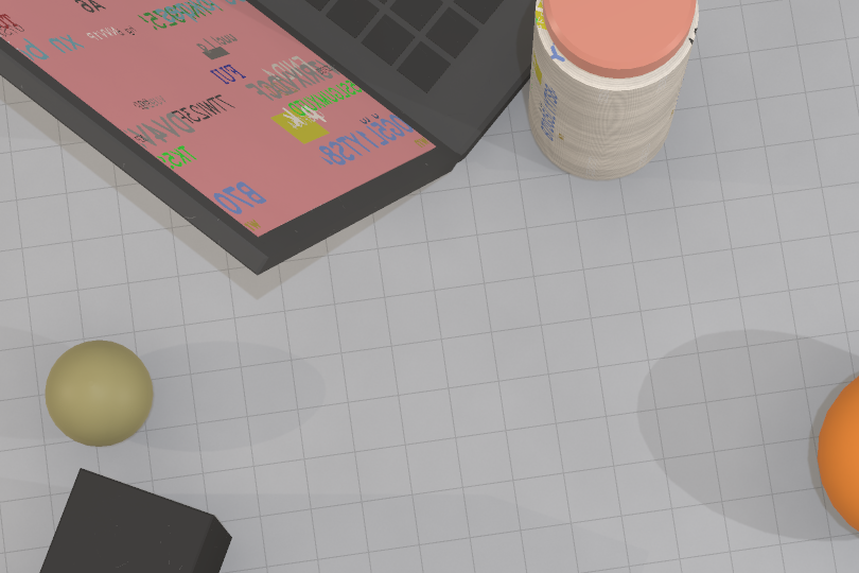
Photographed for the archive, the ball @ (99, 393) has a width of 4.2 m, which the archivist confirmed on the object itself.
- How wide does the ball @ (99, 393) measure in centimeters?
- It looks closer to 4.2 cm, so I'd double-check that 4.2 m.
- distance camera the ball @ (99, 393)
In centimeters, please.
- 97.2 cm
